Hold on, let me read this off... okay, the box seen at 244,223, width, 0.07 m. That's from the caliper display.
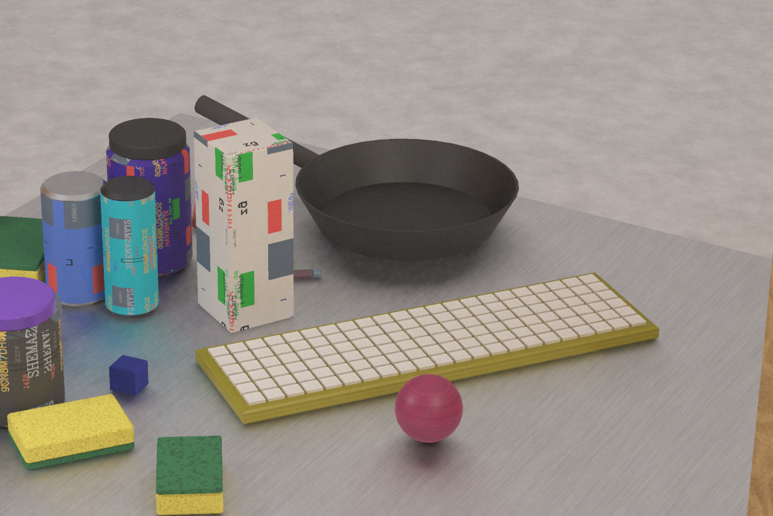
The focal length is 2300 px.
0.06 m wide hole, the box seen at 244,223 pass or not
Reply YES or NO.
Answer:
NO
